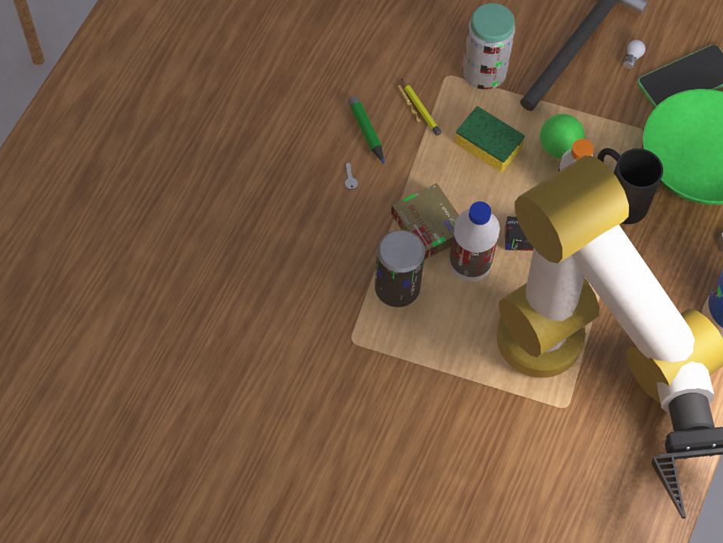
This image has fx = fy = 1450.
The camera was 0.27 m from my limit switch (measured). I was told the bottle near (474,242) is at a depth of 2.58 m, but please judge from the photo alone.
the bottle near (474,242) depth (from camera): 2.01 m.
